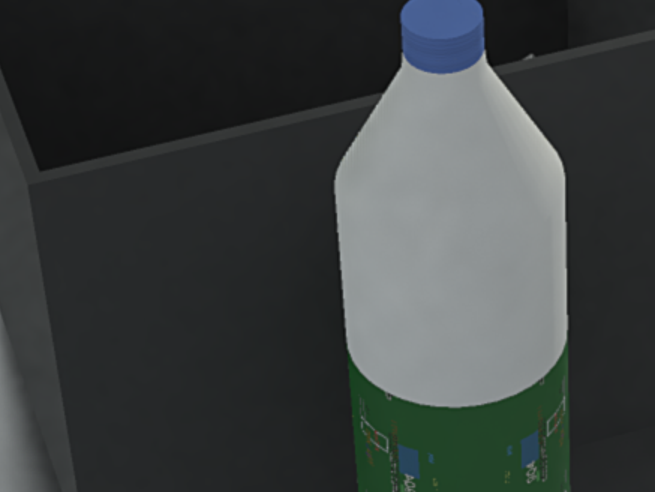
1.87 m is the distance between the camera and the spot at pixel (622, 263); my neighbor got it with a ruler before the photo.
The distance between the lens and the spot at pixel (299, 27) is 2.03 m.
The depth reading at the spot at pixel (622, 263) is 1.87 m.
